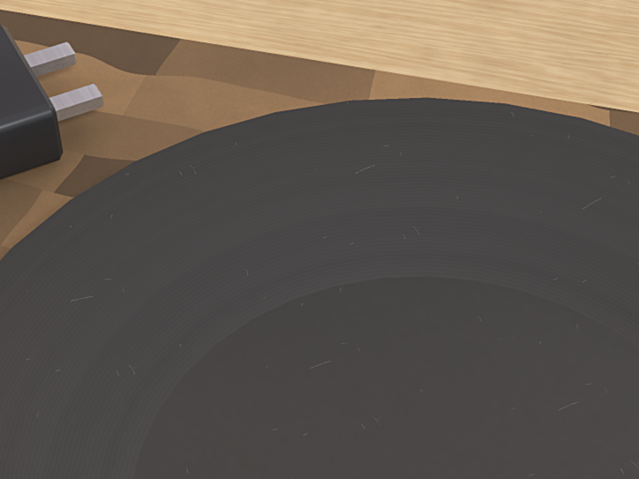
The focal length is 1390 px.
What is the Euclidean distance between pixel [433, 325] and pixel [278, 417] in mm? Roughly 49mm in a straight line.
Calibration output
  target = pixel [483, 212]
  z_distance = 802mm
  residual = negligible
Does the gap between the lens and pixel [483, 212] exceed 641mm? yes
